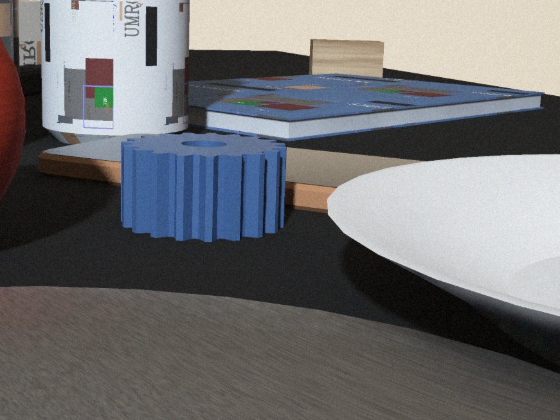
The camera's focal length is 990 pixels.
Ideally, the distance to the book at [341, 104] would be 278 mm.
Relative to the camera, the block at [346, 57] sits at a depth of 764 mm.
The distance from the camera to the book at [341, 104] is 515 mm.
